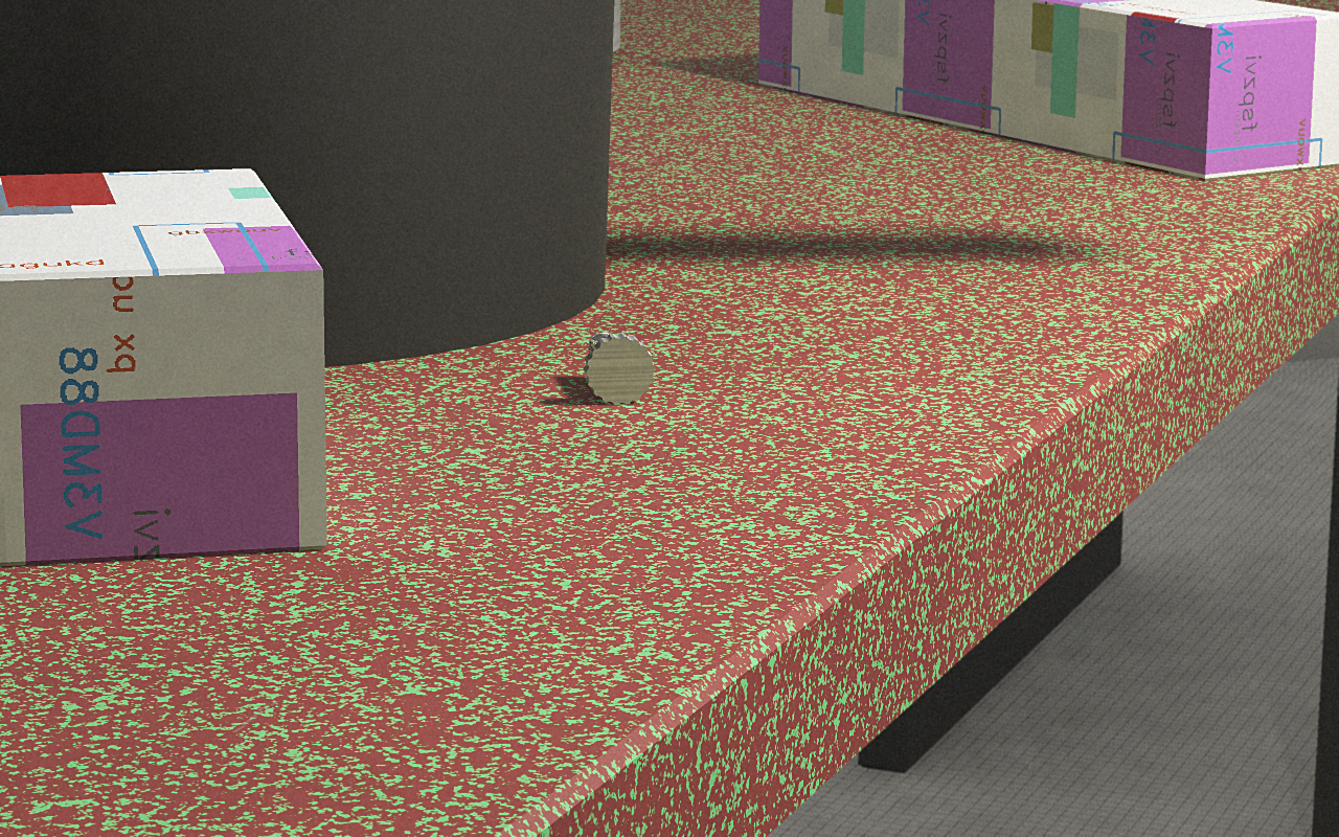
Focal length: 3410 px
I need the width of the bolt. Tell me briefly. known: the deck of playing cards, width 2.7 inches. I'd put it at 0.5 inches.
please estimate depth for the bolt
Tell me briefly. It's 23 inches away.
